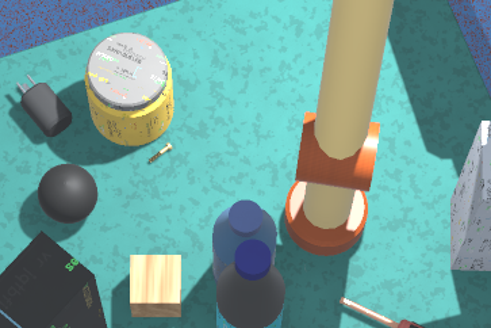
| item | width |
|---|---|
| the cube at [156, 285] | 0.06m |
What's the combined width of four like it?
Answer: Going by the figure you gave, it's 0.24m.
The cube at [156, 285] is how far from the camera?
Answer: That's 1.94m.
